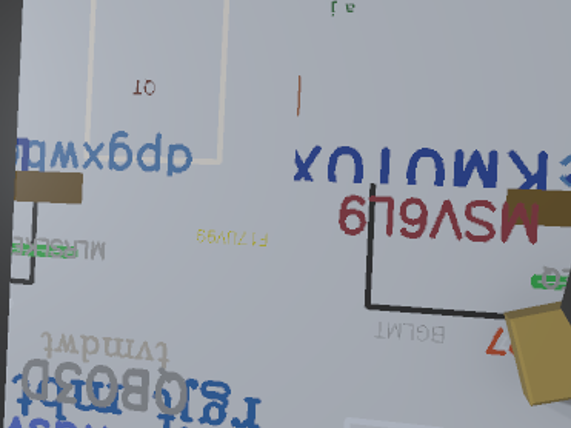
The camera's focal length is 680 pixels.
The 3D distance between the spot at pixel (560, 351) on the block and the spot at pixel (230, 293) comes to 11.5 cm.
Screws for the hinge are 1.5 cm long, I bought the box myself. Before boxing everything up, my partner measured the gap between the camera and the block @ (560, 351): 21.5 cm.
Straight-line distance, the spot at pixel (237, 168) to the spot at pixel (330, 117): 3.9 cm.
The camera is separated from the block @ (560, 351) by 21.5 cm.
